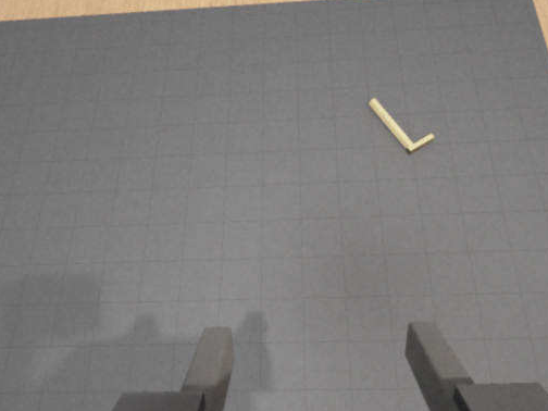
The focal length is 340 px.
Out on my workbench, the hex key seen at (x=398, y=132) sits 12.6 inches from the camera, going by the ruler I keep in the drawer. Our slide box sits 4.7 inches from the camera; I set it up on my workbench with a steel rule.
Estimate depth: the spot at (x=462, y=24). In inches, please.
14.6

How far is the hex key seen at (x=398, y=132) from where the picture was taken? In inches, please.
12.6

